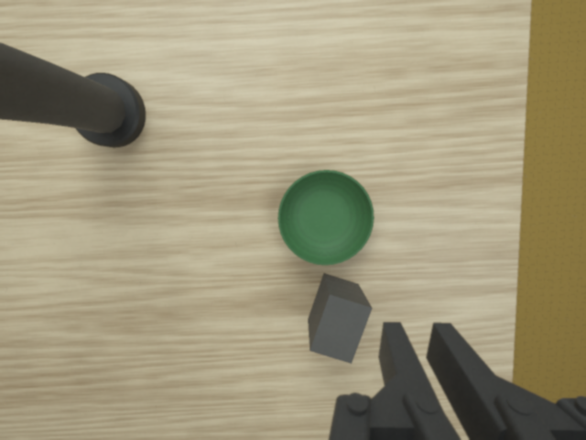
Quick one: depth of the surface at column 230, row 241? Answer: 0.423 m
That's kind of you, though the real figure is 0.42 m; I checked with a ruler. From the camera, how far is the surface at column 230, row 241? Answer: 0.42 m
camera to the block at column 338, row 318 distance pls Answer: 0.348 m
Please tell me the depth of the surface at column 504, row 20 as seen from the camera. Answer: 0.376 m
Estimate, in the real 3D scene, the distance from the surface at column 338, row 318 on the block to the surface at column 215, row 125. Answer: 0.285 m
